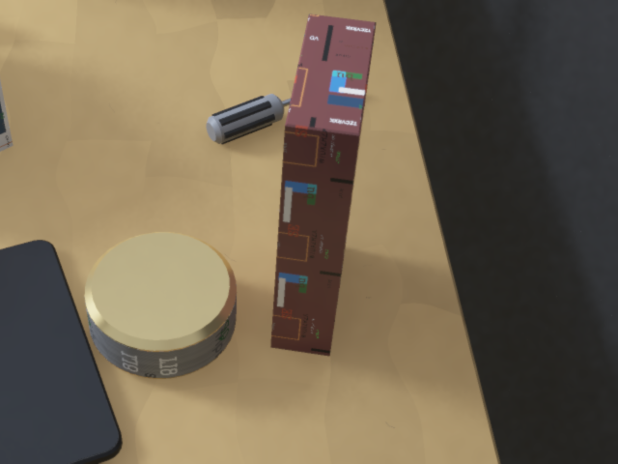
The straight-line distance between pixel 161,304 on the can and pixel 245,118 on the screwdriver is 179 millimeters.
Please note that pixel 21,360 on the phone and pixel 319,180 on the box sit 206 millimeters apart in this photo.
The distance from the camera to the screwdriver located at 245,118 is 721 millimeters.
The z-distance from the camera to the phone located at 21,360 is 592 millimeters.
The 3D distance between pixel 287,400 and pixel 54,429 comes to 127 millimeters.
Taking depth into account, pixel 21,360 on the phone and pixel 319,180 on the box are 206 millimeters apart.
